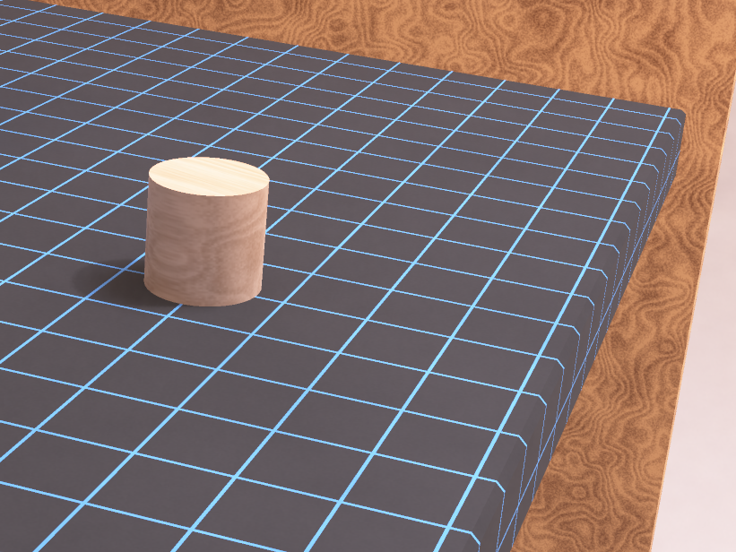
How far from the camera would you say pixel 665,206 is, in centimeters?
78.7 cm
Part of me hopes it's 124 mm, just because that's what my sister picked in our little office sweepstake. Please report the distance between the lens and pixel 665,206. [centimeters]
78.7 cm
